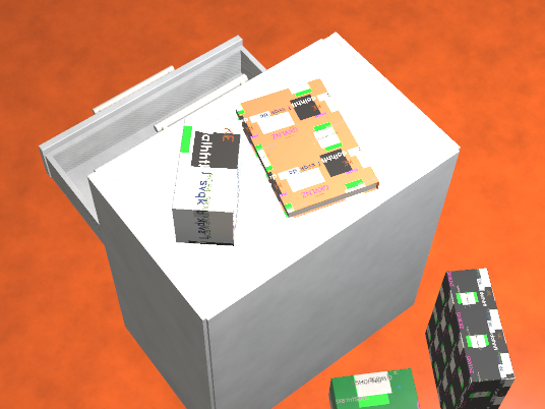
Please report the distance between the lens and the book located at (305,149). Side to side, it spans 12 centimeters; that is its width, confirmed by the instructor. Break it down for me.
Actual span ≈ 12.0 cm (from the question)
Endpoints: (262, 168), (347, 126)
Apparent span = sqrt((347 - 262)^2 + (168 - 126)^2) = 95 px
Focal length ≈ 970 px
Depth = focal length * actual span / apparent span = 970 * 12.0 / 95 = 122.5 cm
